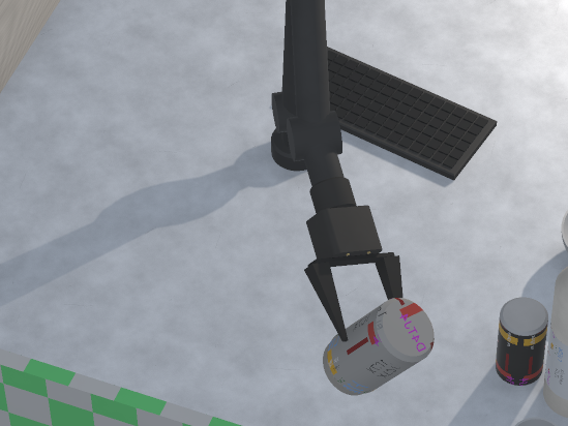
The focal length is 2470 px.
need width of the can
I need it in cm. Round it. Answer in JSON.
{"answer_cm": 6}
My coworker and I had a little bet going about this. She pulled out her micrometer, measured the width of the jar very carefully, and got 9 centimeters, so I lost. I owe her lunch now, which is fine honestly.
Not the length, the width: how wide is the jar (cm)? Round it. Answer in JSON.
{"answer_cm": 9}
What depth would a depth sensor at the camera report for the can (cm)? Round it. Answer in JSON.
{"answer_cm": 346}
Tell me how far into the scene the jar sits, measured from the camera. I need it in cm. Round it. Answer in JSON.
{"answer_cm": 326}
